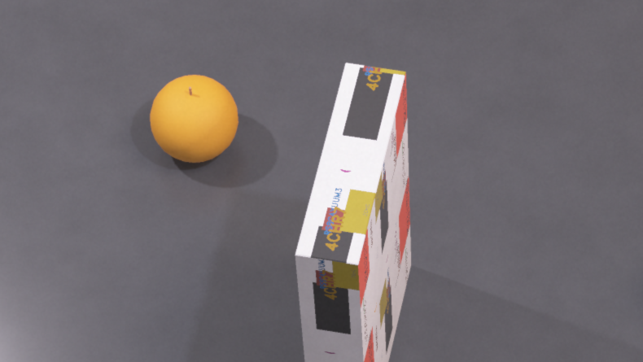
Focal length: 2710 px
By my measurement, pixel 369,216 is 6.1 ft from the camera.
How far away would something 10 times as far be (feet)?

61 ft

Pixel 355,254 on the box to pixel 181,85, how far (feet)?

1.2 ft

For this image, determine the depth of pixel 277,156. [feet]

7.2 ft

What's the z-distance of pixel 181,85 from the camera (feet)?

7.1 ft

